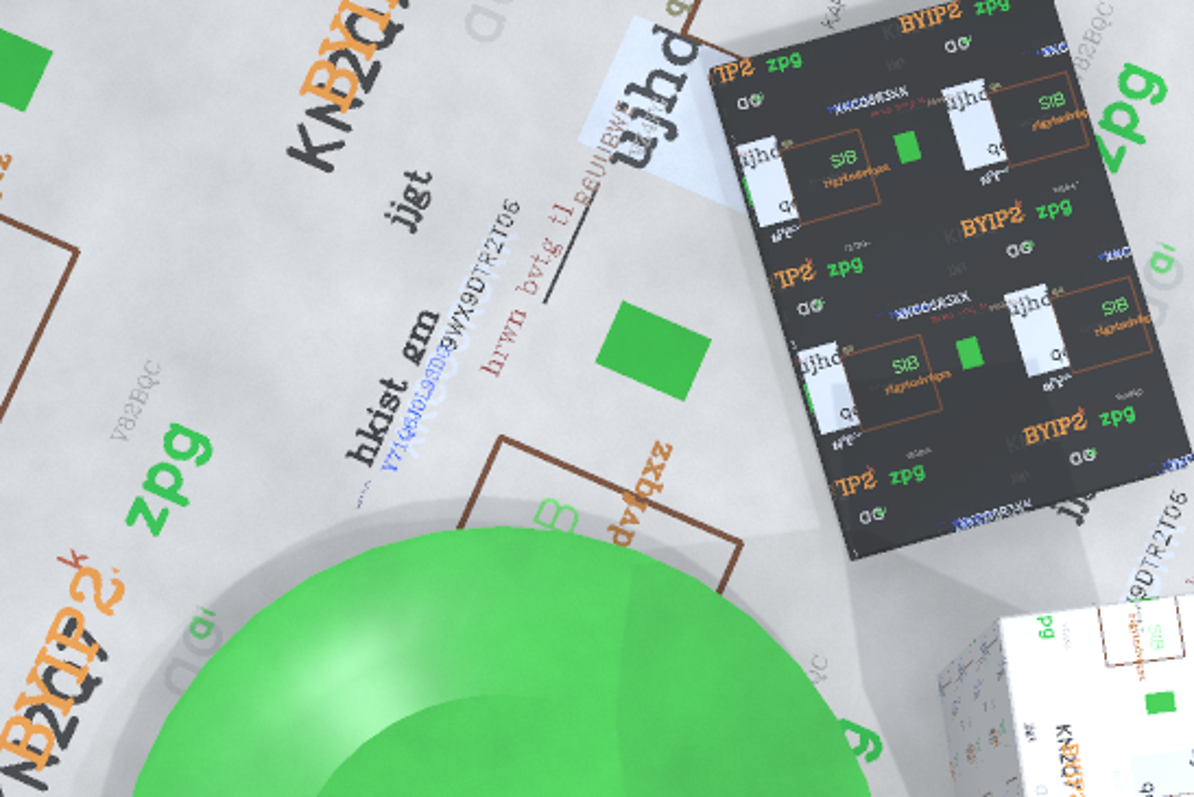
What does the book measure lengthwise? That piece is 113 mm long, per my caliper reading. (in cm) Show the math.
True size ≈ 11.3 cm (as stated)
No estimate is needed, so the answer is 11.3 cm.
